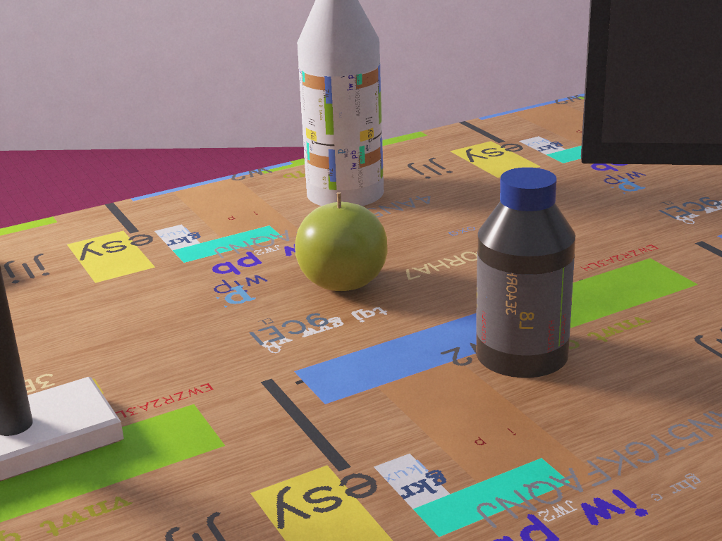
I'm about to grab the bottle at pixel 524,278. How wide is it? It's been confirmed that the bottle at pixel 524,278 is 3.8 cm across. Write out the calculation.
Actual size = 3.8 cm (from the question)
No estimate is needed, so the answer is 3.8 cm.
